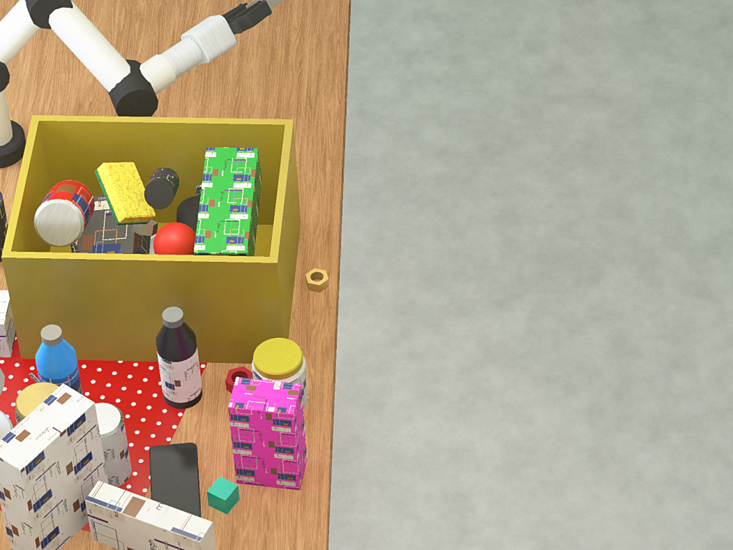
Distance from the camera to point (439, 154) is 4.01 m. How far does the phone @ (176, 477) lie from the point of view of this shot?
2.92 m
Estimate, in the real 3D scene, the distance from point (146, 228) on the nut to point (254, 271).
0.18 m
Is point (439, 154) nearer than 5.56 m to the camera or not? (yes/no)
Yes
